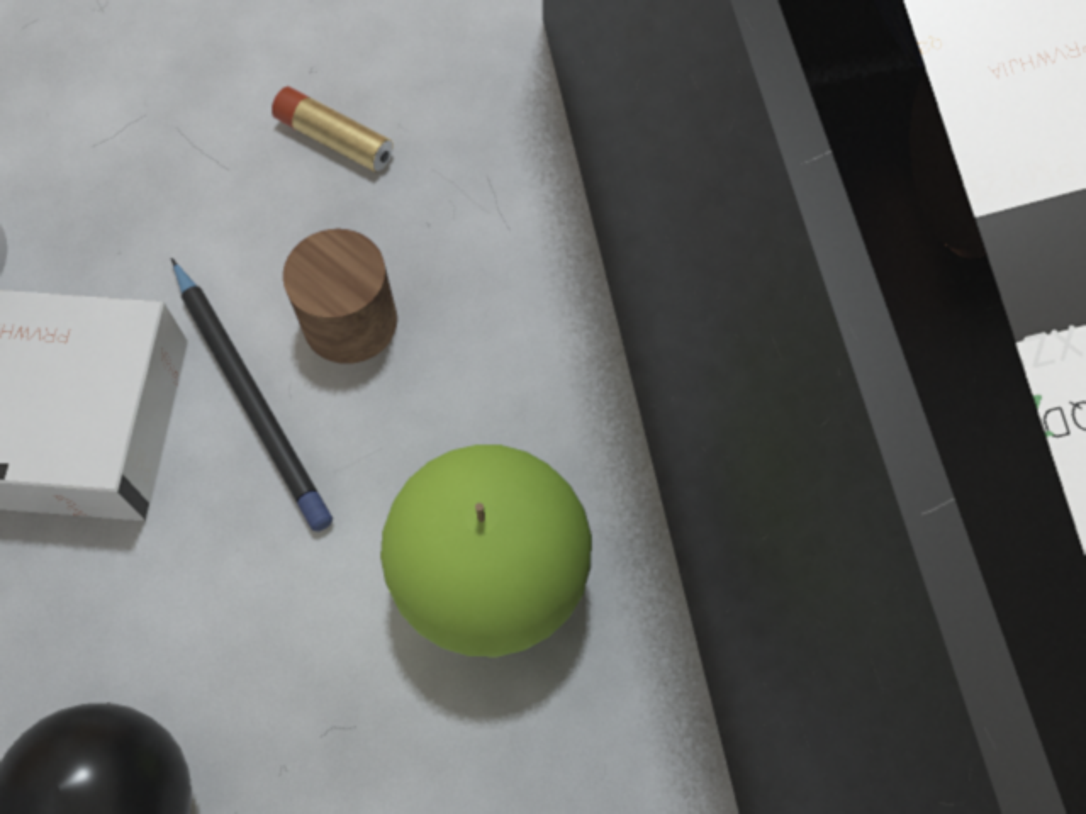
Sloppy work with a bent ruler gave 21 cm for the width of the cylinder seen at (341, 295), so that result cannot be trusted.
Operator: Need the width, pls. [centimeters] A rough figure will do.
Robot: 3 cm
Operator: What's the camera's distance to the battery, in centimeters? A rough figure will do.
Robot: 47 cm
